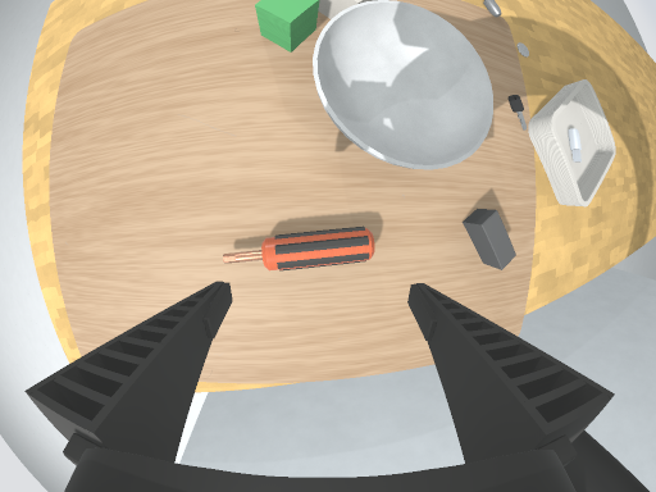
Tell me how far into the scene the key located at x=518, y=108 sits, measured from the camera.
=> Roughly 20.4 cm
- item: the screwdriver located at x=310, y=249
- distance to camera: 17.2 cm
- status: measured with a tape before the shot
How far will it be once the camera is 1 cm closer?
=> 16.2 cm
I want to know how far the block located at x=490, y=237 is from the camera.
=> Roughly 18.1 cm
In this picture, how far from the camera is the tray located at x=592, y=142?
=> Roughly 21 cm
